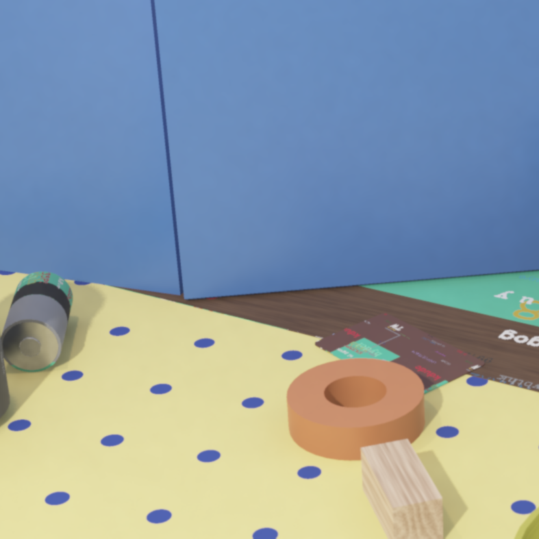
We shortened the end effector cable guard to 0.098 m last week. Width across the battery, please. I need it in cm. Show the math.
Distance ≈ 83.6 cm
Endpoints: (7, 314), (66, 328)
Size in the image = √((66 − 7)² + (328 − 314)²) = 61 px
Focal length ≈ 1520 px
True size = distance × size in the image ÷ focal length = 83.6 × 61 ÷ 1520 = 3.4 cm
